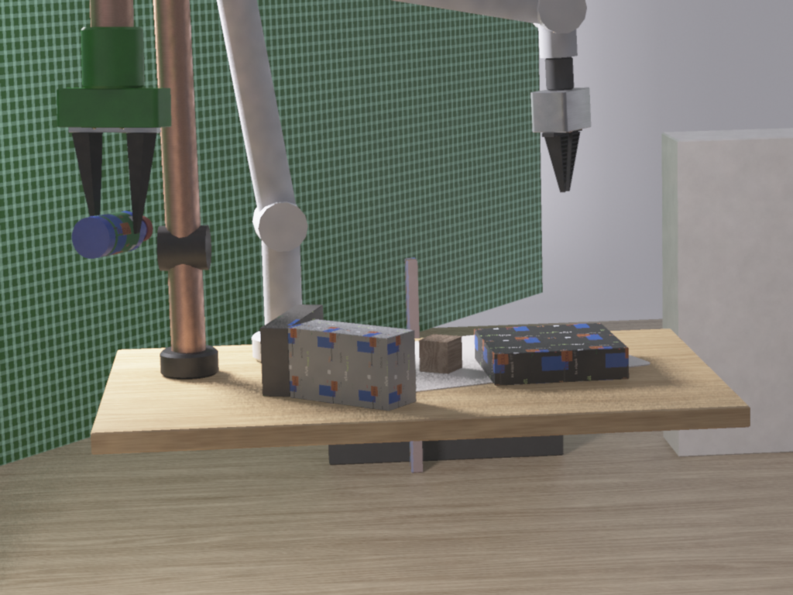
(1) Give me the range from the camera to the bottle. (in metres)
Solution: 2.33
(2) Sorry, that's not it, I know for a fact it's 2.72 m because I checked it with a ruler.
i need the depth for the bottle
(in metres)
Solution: 2.72
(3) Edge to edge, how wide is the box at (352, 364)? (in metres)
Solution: 0.13
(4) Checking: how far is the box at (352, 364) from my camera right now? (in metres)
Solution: 3.2
